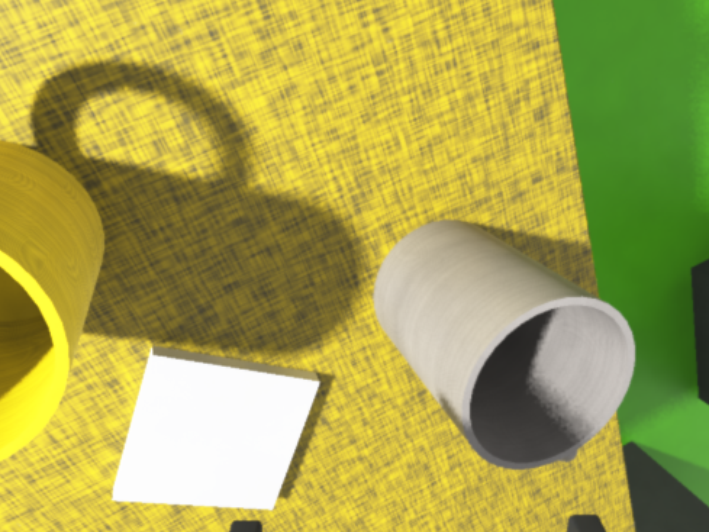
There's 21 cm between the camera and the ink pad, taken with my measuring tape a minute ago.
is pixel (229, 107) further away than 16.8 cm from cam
Yes.
